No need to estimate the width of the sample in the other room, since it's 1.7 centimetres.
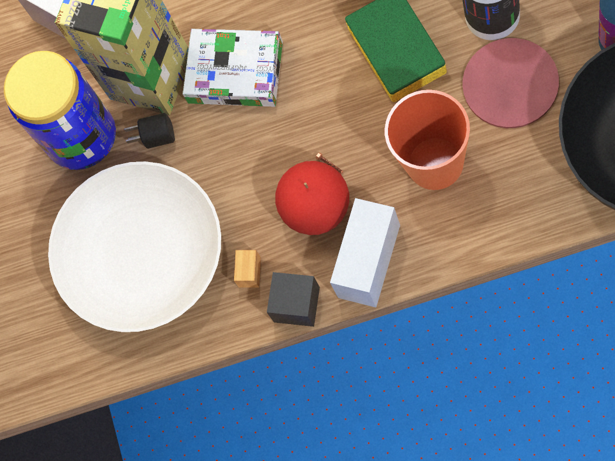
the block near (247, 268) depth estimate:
160 centimetres.
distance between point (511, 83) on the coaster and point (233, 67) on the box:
28 centimetres.
